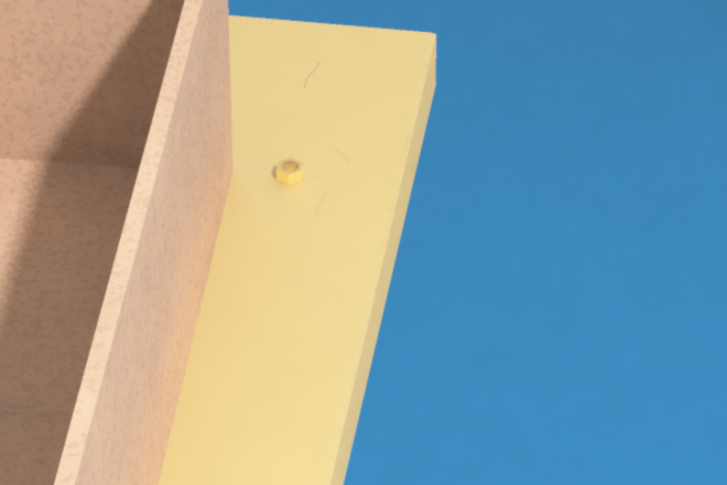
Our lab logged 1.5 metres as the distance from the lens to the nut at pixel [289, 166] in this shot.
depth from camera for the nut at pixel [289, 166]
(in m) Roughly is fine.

1.5 metres

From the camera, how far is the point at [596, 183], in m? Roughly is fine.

around 2.9 metres

